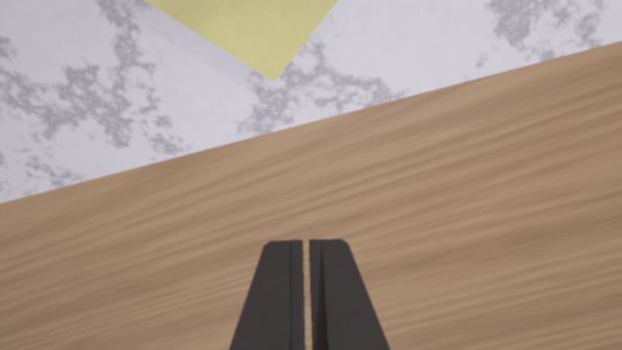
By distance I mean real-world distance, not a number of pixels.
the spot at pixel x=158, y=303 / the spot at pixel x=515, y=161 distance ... 27.8 centimeters
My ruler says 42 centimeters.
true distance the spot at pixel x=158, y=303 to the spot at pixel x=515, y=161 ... 42 centimeters
